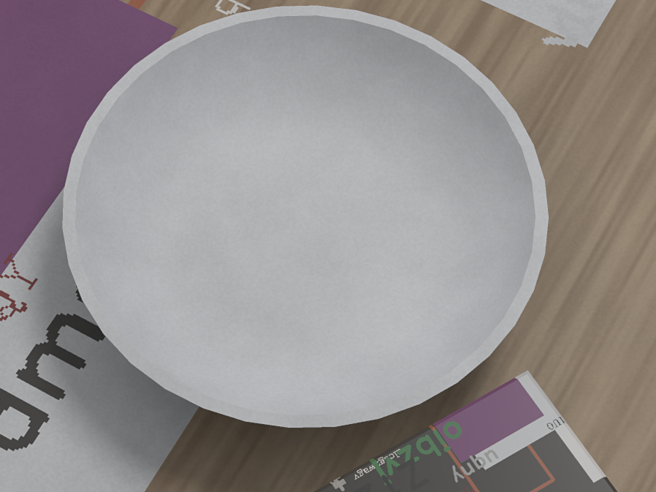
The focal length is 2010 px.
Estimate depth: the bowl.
around 486 mm

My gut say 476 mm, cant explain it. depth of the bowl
around 486 mm

